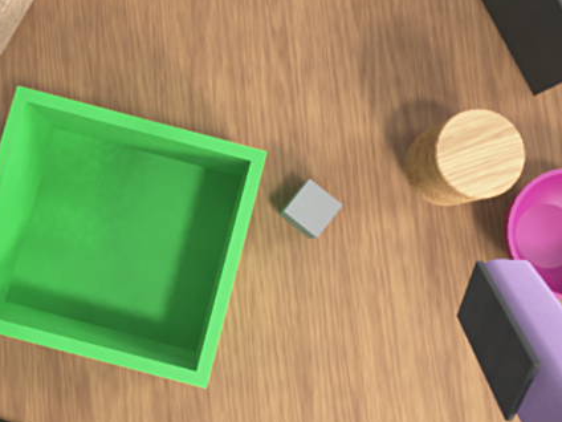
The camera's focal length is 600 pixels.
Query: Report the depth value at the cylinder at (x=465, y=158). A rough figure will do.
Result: 40 cm
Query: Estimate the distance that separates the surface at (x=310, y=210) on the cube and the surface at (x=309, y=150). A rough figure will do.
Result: 5 cm
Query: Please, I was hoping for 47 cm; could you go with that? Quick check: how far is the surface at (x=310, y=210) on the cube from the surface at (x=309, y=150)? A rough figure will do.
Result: 5 cm
